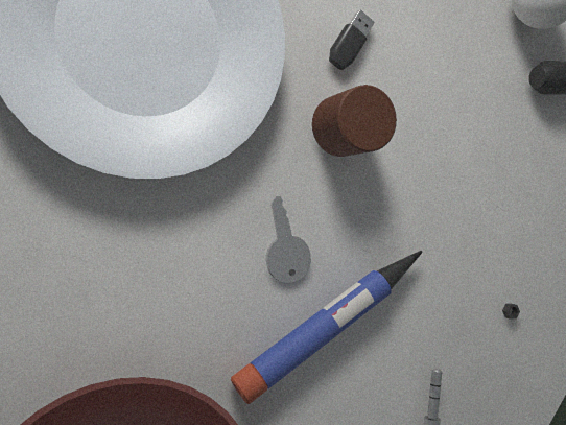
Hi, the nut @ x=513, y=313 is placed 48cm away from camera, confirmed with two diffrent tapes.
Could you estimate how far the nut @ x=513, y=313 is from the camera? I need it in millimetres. 480 millimetres
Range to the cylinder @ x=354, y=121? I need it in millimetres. 377 millimetres
